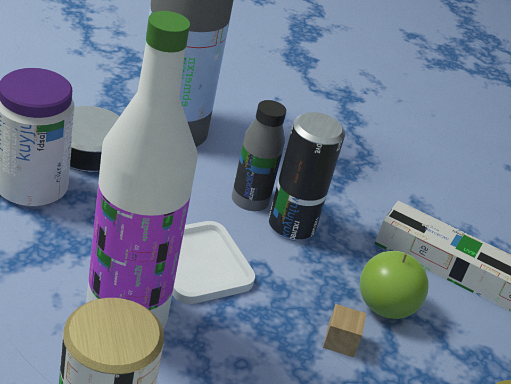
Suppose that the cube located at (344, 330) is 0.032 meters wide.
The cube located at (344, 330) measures 0.032 meters across.
